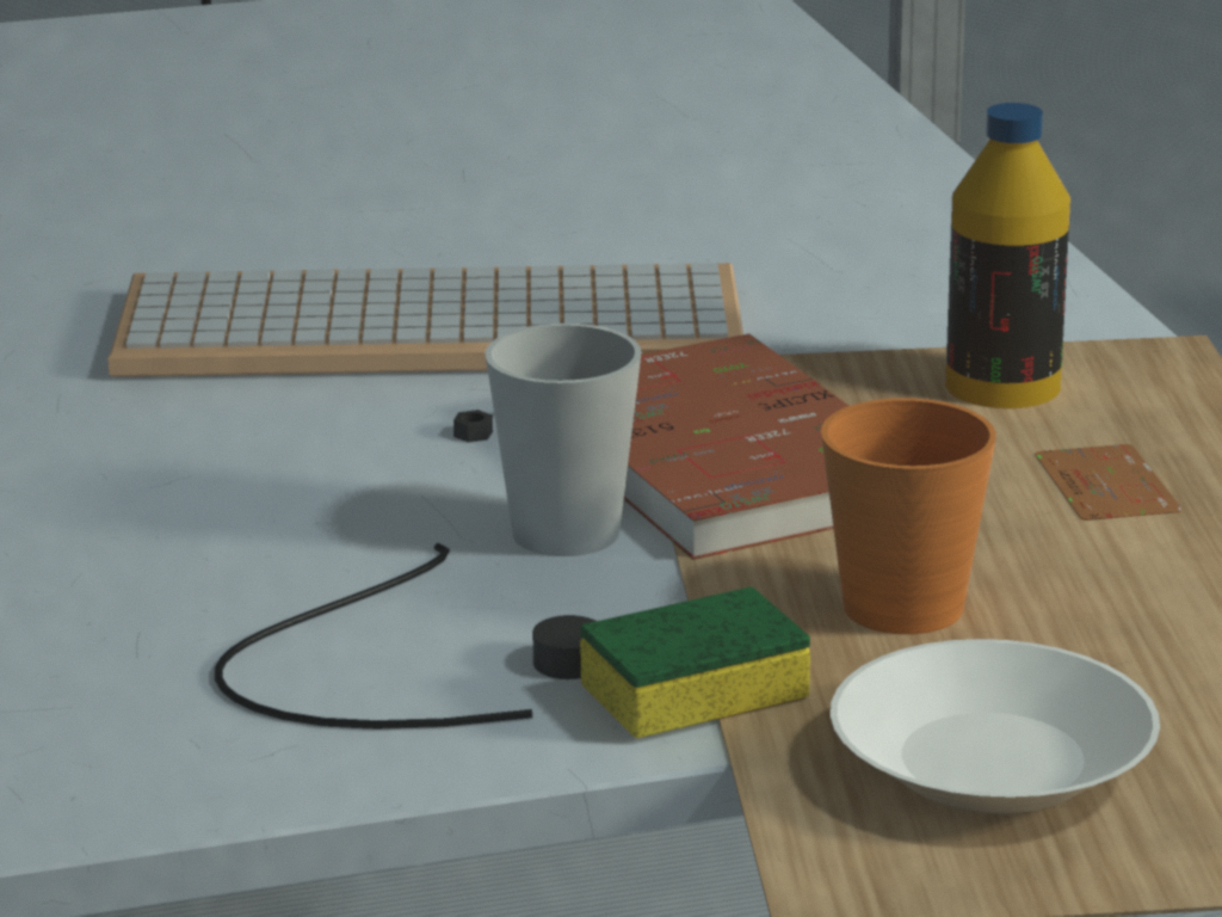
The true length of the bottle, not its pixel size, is 0.5ft.
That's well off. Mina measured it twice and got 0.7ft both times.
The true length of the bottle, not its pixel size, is 0.7ft.
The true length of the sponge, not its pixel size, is 0.4ft.
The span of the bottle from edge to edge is 0.3ft.
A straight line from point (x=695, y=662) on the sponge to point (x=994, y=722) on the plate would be 0.6ft long.
